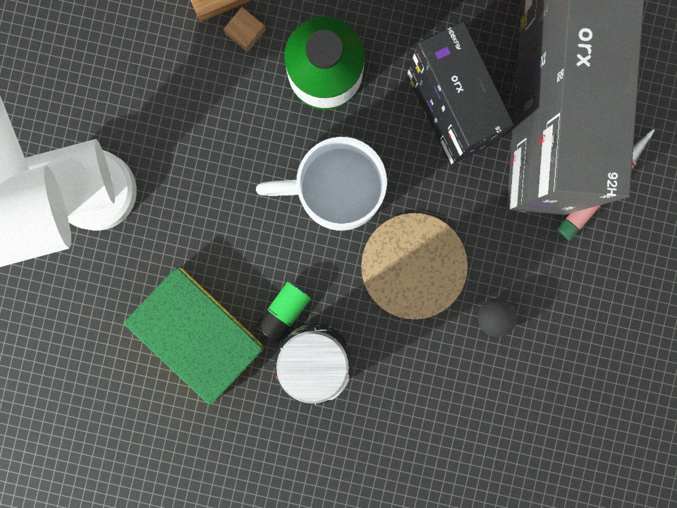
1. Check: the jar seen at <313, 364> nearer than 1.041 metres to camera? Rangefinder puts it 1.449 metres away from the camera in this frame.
nope
